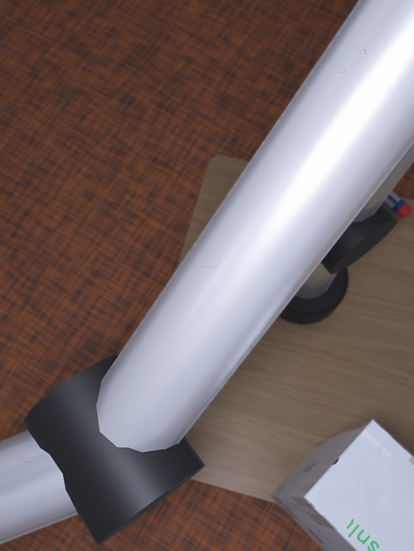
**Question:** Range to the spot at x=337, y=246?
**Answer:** 0.42 metres

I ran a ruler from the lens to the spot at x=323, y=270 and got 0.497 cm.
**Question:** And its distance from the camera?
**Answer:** It looks closer to 0.497 metres, so I'd double-check that 0.497 cm.

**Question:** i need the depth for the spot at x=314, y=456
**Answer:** 0.484 metres

